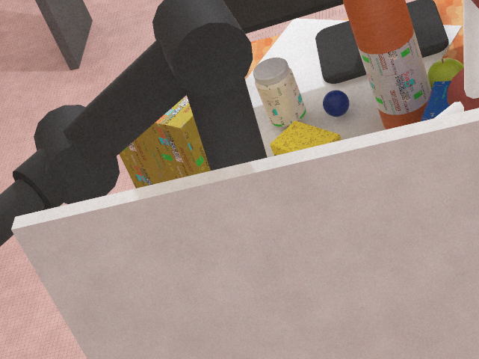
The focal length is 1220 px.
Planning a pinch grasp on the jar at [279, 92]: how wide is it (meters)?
0.06 m

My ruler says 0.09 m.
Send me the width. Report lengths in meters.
0.09 m

